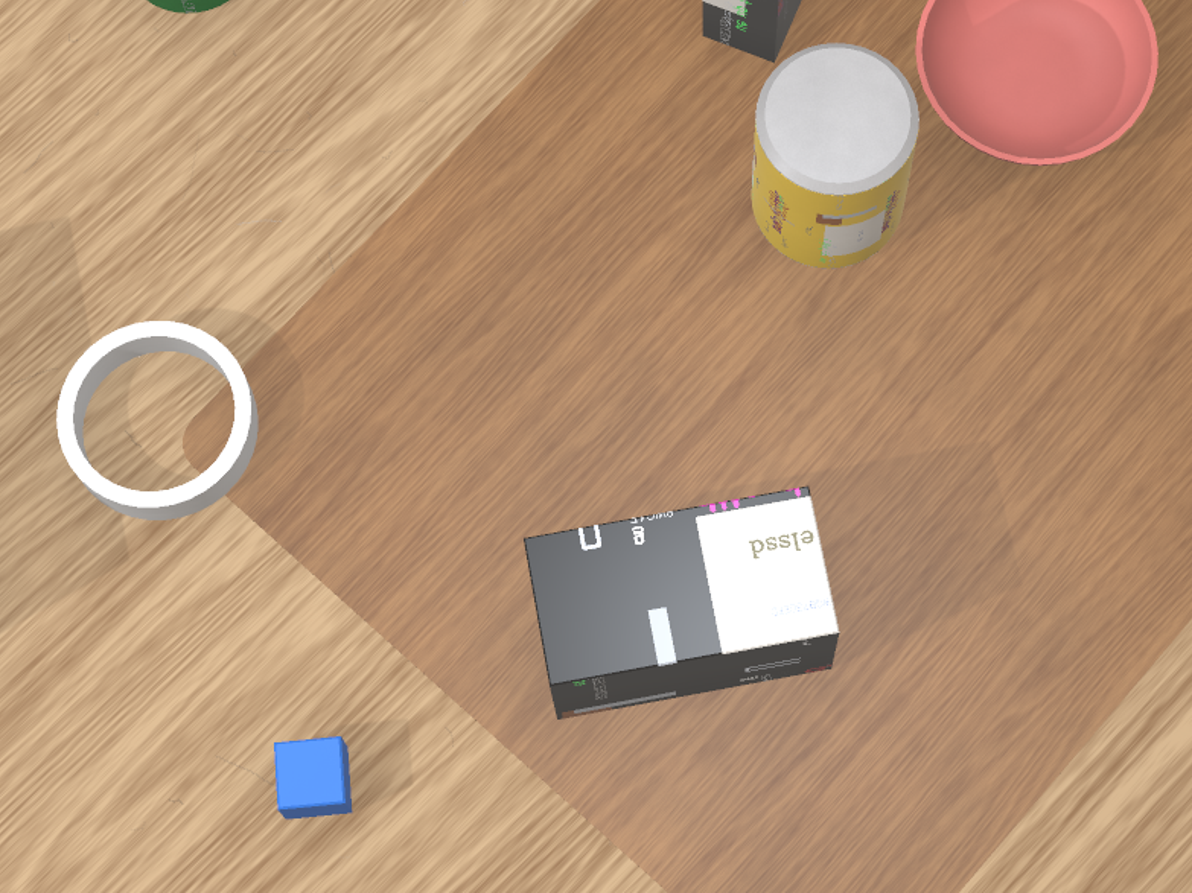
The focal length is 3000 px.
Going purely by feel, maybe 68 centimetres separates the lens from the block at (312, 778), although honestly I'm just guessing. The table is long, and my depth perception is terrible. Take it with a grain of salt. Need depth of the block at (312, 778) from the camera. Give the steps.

Physical size ≈ 3.3 cm
Endpoints: (275, 780), (348, 775)
Size in pixels = √((348 − 275)² + (780 − 775)²) = 73 px
Distance = focal length × physical size ÷ size in pixels = 3000 × 3.3 ÷ 73 = 135.6 cm
